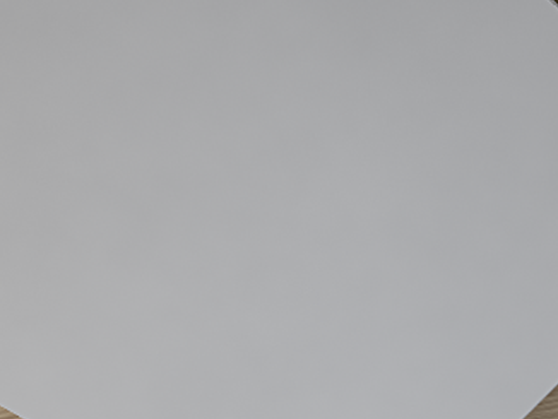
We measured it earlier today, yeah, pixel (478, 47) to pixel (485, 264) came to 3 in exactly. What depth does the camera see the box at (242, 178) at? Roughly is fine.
12 in.
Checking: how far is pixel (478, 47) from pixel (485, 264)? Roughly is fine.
3 in.
